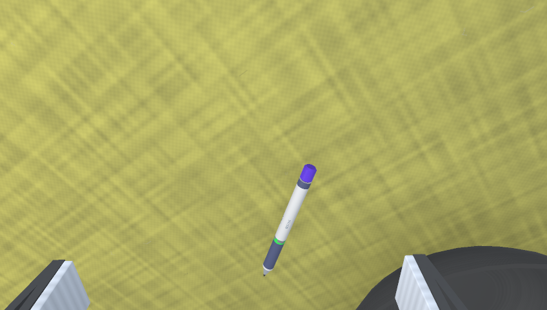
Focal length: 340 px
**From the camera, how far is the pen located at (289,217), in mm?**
200 mm

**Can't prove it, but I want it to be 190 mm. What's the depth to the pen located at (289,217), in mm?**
200 mm

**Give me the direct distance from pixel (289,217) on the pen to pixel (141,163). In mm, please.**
91 mm

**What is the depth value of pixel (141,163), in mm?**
192 mm

